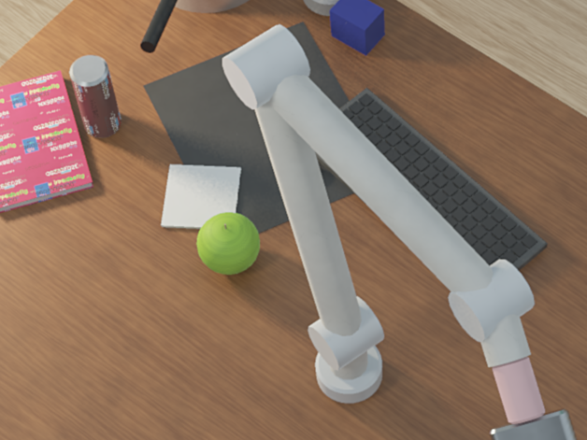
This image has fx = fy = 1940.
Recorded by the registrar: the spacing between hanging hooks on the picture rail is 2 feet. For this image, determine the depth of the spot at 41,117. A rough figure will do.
9 feet

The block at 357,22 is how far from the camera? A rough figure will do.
9 feet

